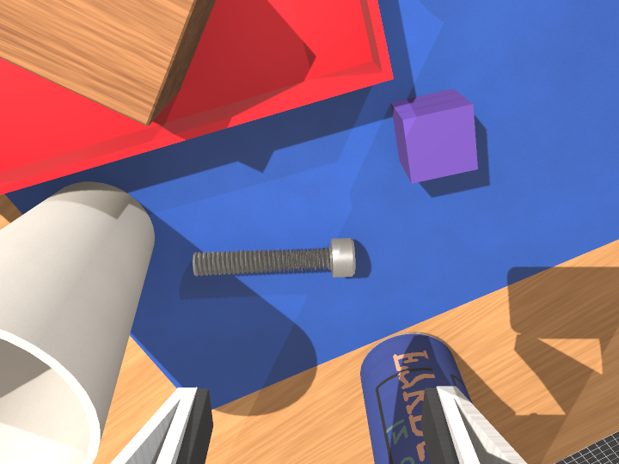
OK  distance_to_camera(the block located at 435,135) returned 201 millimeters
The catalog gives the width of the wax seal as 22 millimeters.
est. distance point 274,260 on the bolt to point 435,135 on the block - 93 millimeters
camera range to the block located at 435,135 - 201 millimeters
